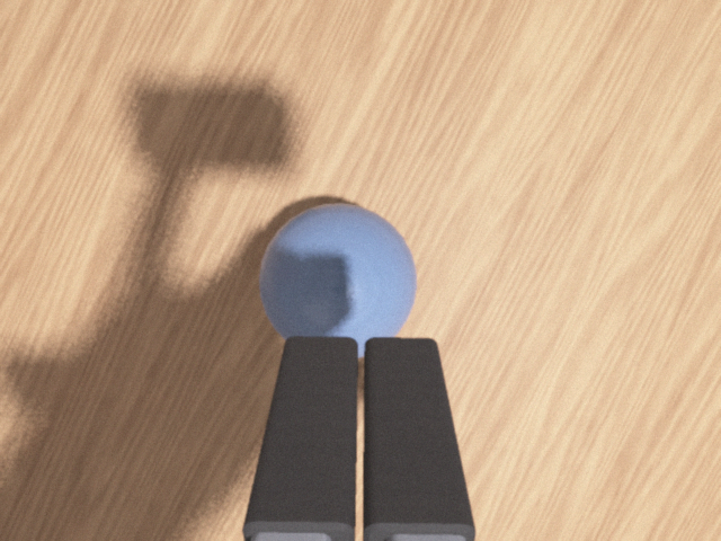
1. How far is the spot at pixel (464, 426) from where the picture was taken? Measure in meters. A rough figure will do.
Around 0.19 m.
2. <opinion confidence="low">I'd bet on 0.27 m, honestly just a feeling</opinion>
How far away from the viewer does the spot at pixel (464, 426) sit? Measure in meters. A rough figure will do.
Around 0.19 m.
